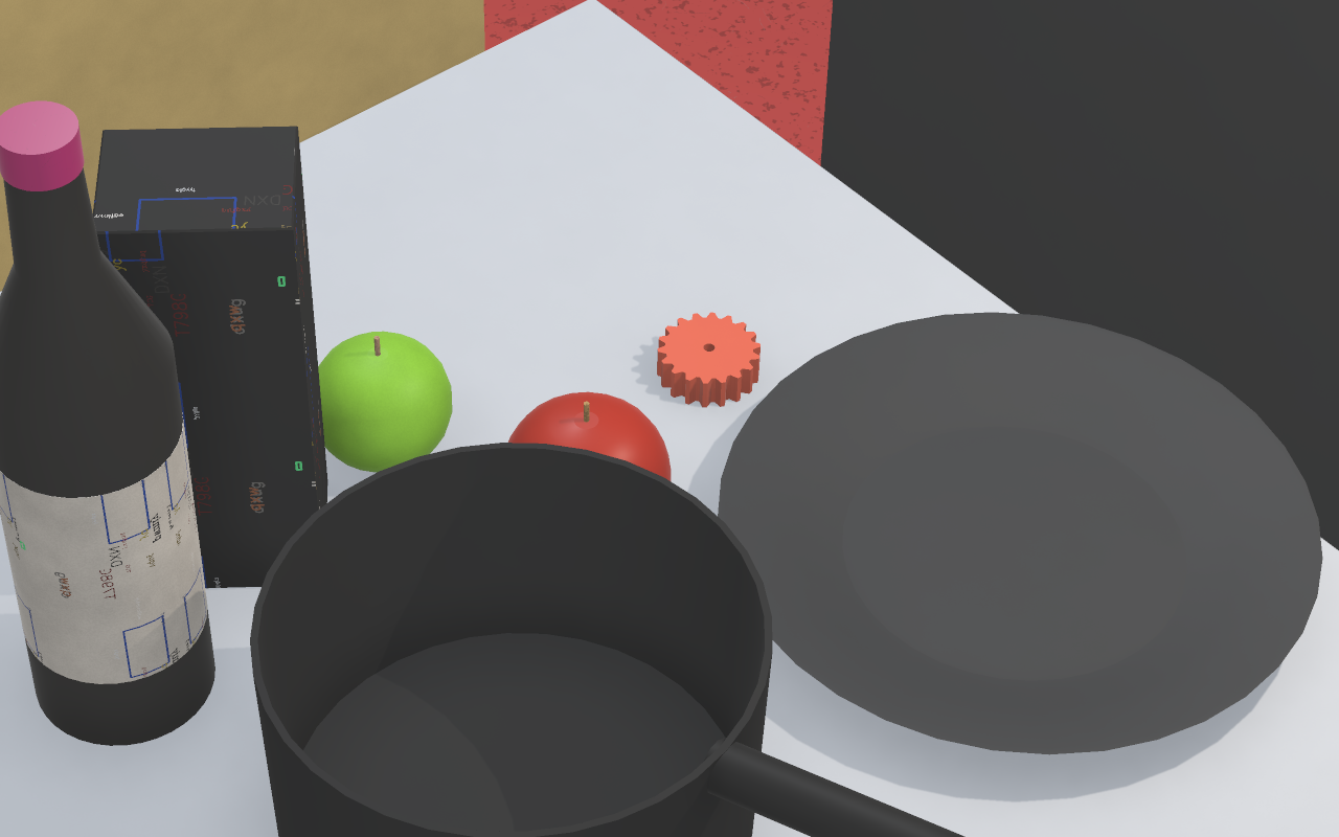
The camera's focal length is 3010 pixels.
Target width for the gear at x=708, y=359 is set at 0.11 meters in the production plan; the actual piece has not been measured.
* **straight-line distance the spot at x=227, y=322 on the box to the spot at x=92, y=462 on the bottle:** 0.097 meters
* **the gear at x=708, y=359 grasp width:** 0.047 meters
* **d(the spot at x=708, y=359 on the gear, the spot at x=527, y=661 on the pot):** 0.193 meters
